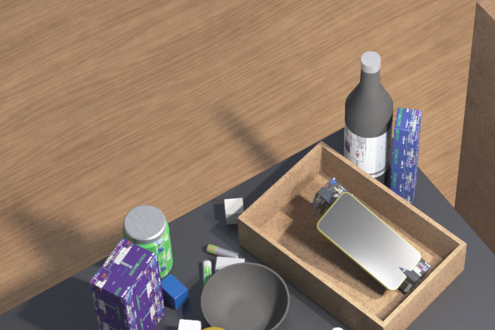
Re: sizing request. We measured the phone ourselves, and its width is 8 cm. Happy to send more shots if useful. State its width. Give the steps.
True size ≈ 8.0 cm (as stated)
There's nothing to calculate: the width is 8.0 cm.
